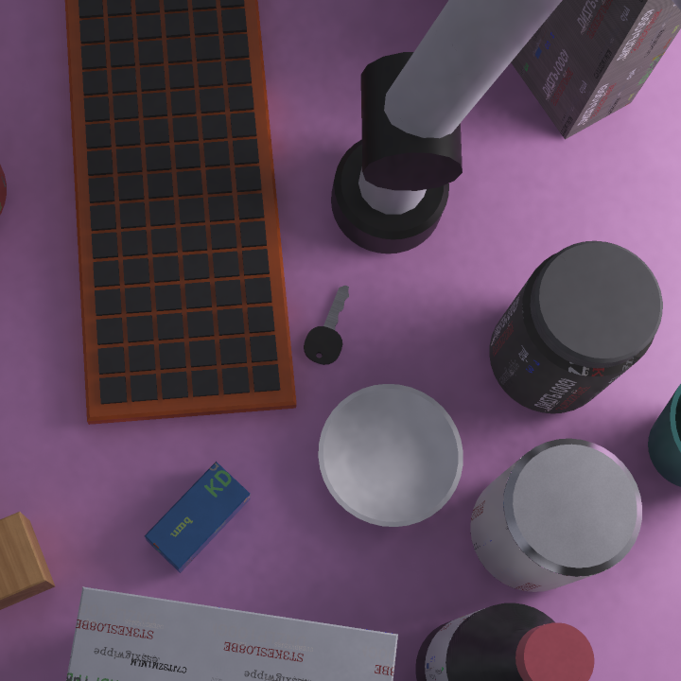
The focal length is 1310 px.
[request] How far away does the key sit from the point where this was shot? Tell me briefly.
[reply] Approximately 83.5cm.
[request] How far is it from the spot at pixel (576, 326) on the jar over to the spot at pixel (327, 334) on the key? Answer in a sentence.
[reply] I get 17.6cm.
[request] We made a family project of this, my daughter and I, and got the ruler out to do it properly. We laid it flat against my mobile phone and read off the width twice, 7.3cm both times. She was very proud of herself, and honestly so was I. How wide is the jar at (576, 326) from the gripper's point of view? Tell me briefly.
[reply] Something like 7.3cm.
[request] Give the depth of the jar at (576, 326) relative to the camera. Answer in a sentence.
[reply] It's about 71.2cm away.
